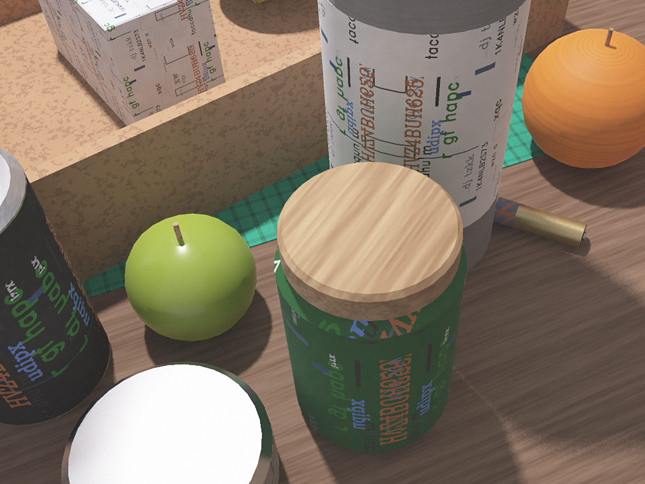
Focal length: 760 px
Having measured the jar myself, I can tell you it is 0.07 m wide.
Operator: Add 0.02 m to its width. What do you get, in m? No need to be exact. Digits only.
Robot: 0.09
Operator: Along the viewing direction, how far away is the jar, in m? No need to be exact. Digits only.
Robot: 0.27
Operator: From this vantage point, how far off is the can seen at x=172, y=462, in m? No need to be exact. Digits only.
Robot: 0.32
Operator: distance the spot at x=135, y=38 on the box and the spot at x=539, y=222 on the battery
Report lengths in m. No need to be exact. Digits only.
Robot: 0.25
